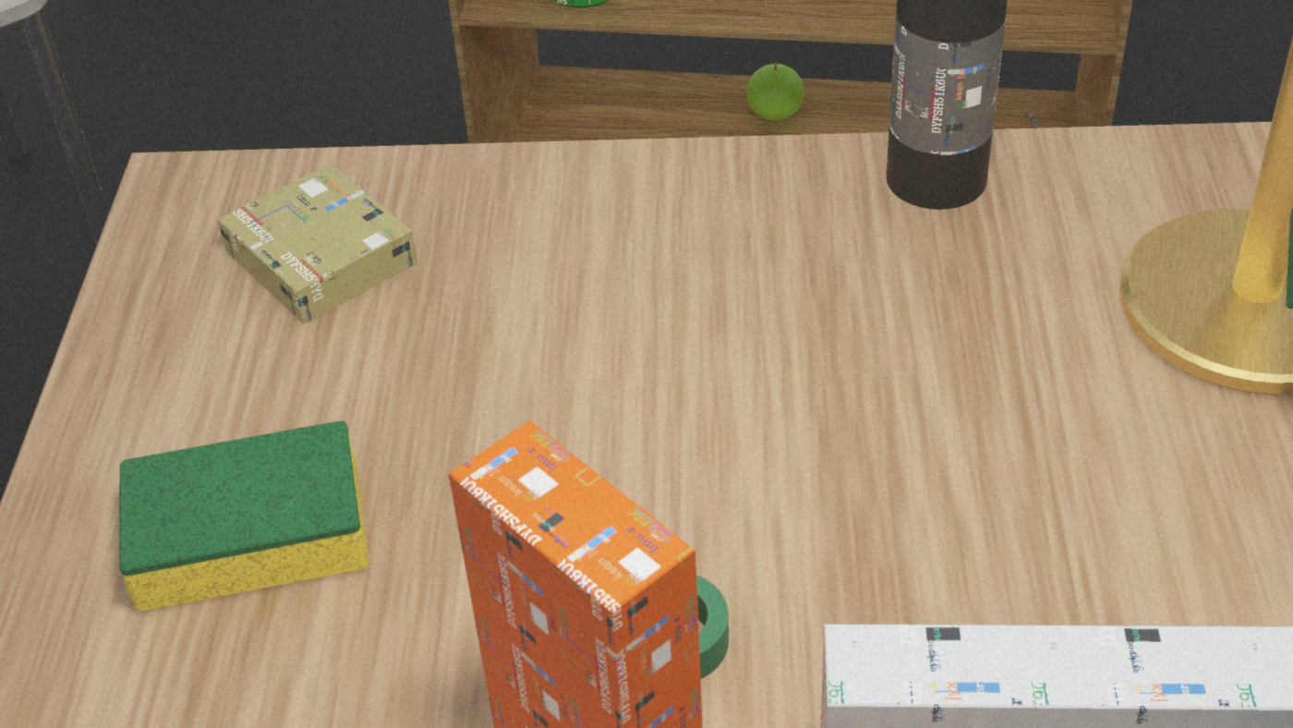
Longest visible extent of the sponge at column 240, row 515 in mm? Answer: 114
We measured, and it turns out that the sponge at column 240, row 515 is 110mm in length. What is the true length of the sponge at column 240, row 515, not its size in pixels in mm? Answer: 110
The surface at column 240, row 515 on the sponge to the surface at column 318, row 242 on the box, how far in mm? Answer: 205
